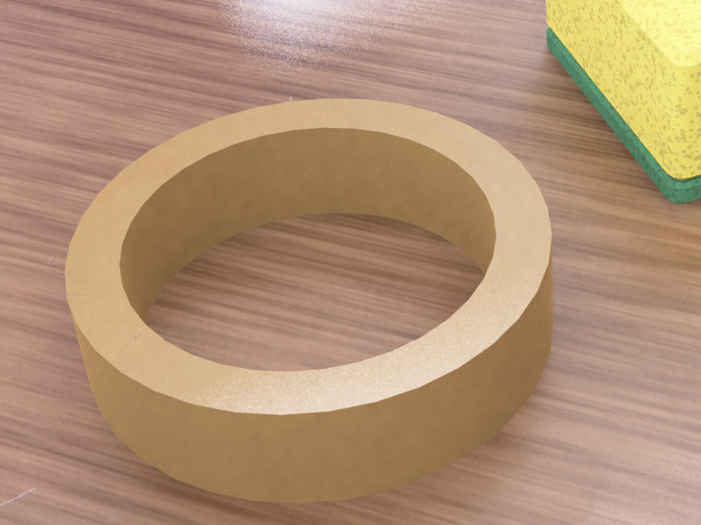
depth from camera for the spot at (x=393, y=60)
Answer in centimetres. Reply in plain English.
43.2 cm from the camera.
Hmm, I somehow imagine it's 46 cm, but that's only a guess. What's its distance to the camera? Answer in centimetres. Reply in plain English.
Looks like 43.2 cm.
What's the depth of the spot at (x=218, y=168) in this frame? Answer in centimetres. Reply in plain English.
37.1 cm, roughly.
